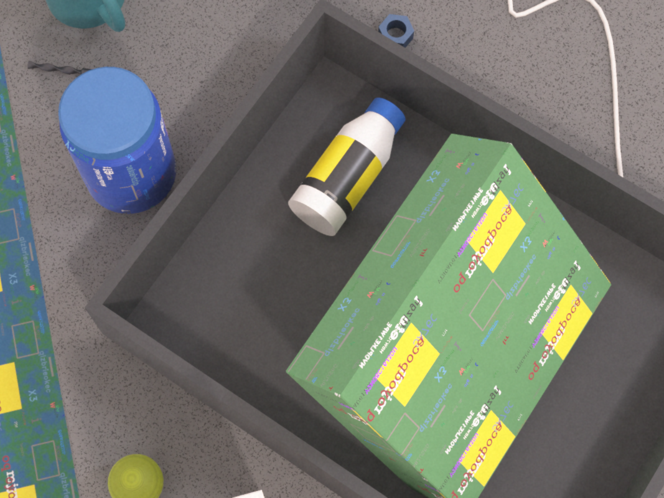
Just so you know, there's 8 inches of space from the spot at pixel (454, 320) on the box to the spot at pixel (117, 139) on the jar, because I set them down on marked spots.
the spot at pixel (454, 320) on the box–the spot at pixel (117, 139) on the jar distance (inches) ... 8
